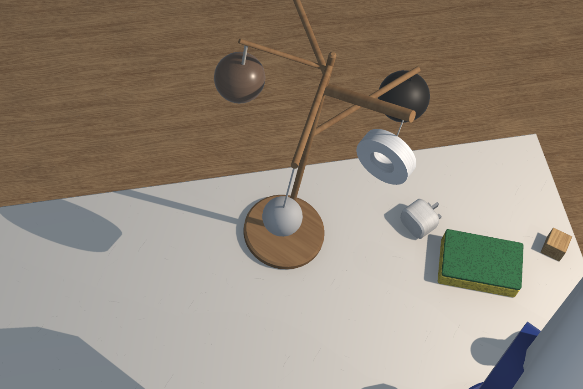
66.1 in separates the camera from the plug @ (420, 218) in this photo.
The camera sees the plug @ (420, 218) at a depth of 66.1 in.
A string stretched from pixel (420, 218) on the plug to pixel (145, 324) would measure 15.8 in.
